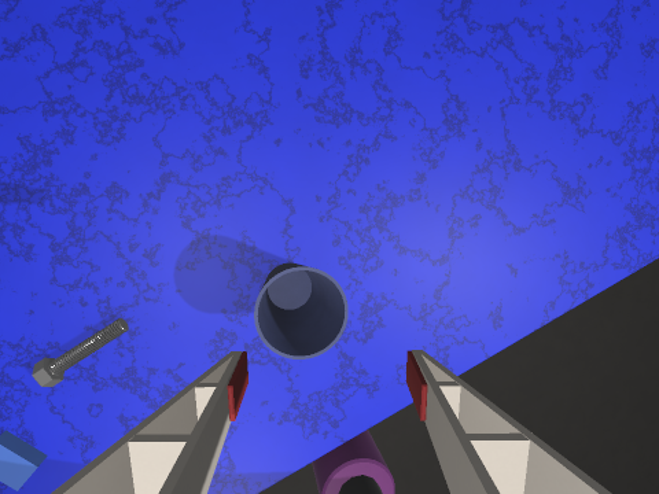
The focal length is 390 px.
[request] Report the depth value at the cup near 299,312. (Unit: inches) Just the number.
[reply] 16.7
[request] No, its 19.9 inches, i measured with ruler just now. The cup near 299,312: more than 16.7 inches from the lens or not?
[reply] yes
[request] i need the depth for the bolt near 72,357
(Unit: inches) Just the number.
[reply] 17.9
